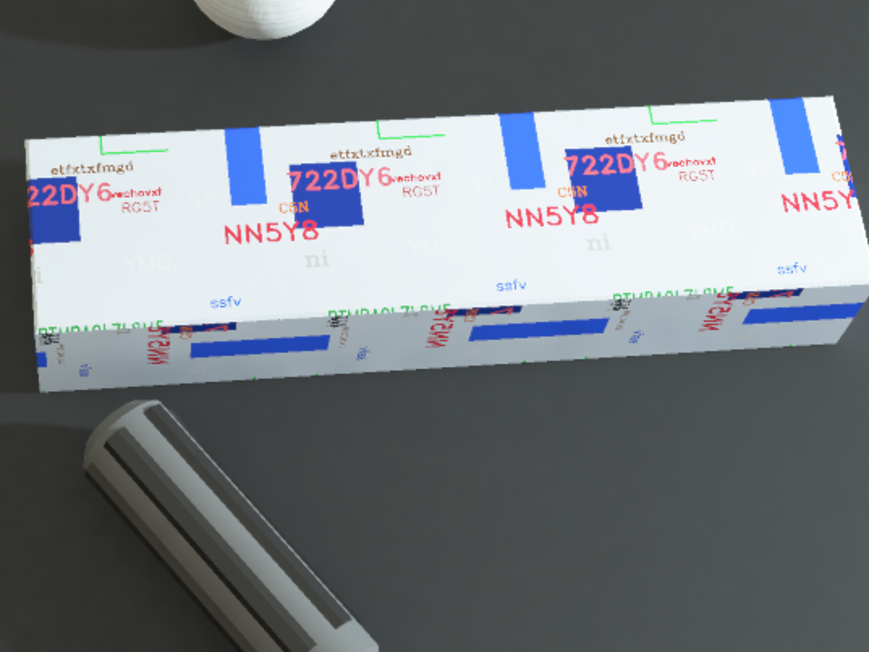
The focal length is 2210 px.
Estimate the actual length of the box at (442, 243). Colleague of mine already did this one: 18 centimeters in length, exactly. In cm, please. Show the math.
True span = 18.0 cm (from the question)
No estimate is needed, so the answer is 18.0 cm.
